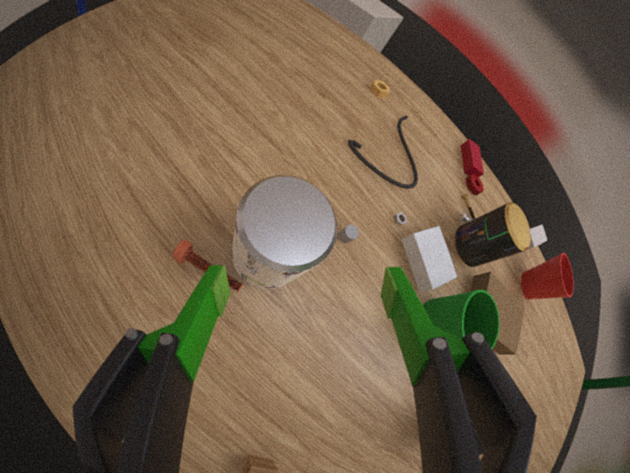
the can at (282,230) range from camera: 0.175 metres
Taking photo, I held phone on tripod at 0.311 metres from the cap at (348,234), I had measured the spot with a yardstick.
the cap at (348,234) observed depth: 0.311 metres
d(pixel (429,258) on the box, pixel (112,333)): 0.395 metres
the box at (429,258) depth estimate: 0.331 metres
